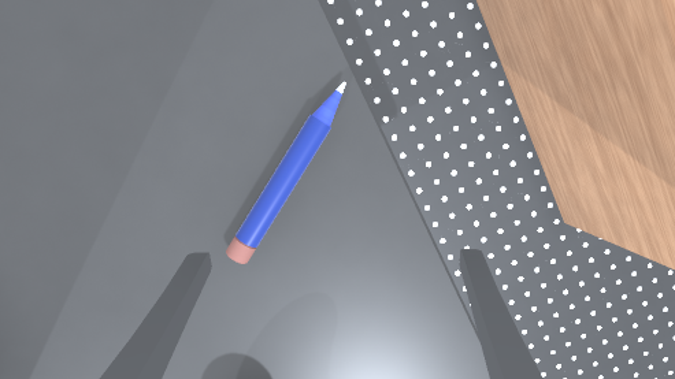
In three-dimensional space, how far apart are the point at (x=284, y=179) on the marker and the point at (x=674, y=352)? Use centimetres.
I'd say 116.9 cm.
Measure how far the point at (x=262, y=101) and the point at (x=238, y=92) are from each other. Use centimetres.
I get 1.4 cm.
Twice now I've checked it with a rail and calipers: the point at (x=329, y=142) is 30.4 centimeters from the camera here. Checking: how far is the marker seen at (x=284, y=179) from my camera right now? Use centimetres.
The depth is 29.1 cm.
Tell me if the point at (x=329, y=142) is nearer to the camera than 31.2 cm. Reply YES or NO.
YES
